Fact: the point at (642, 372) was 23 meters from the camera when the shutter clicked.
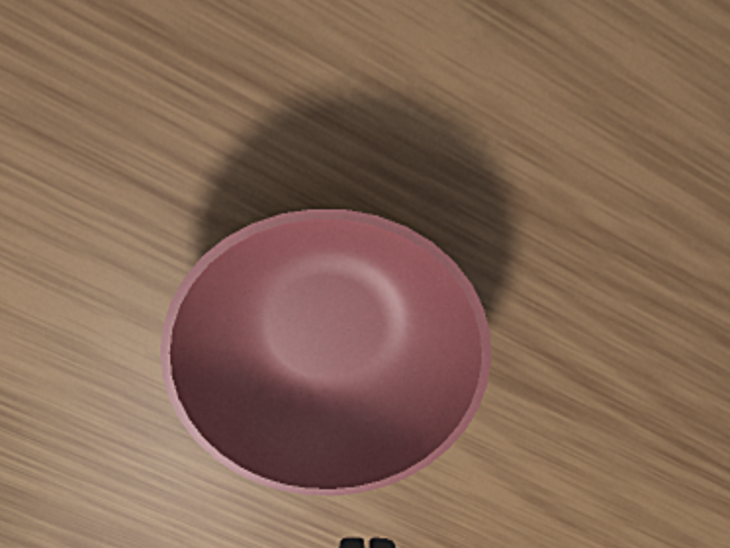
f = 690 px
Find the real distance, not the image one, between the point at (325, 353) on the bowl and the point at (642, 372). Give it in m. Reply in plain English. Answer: Straight line: 0.116 meters.
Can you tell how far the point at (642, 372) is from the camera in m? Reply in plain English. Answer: 23 meters can't be right. It looks like about 0.259 meters.
